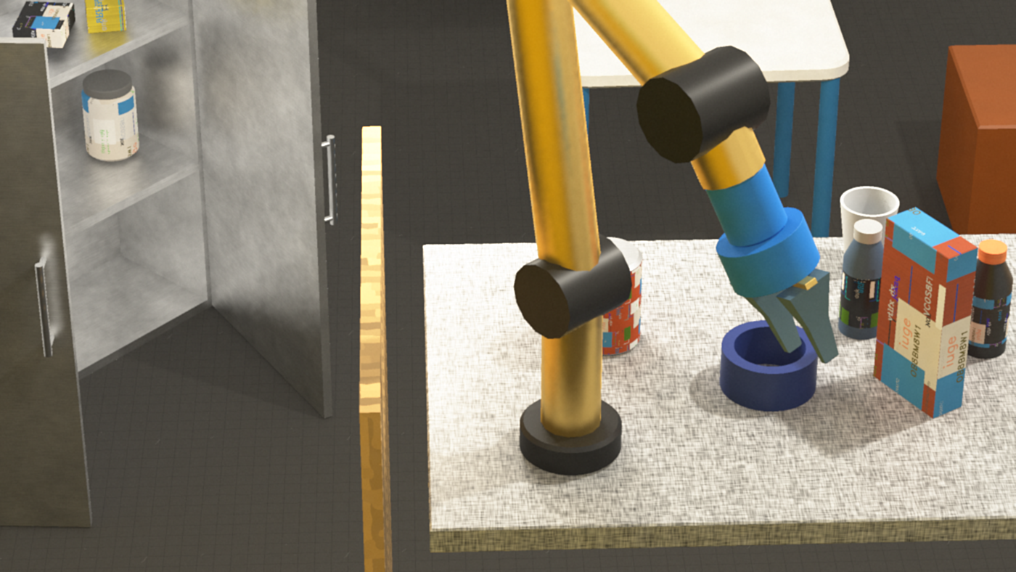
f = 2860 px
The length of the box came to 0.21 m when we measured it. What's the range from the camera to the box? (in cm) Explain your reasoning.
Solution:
Real size = 21.0 cm (as stated)
Edges: (915, 405), (933, 219)
Size in the image = √((933 − 915)² + (405 − 219)²) = 187 px
Distance = focal length × real size ÷ size in the image = 2860 × 21.0 ÷ 187 = 321.2 cm
